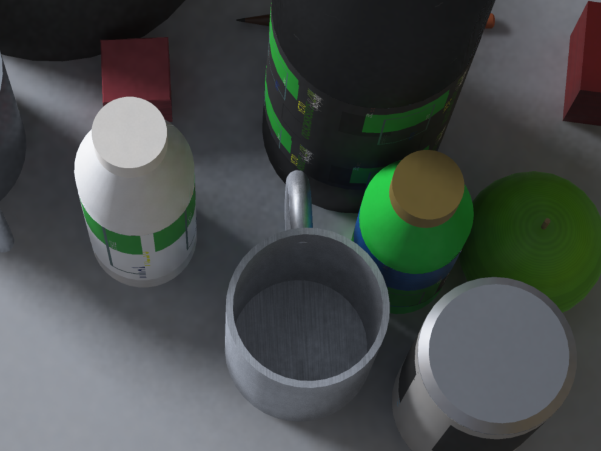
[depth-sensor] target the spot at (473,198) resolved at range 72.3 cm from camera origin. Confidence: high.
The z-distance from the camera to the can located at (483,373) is 60.3 cm.
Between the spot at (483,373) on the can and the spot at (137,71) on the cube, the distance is 19.2 cm.
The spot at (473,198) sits 72.3 cm from the camera.
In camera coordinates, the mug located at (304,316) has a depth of 70.4 cm.
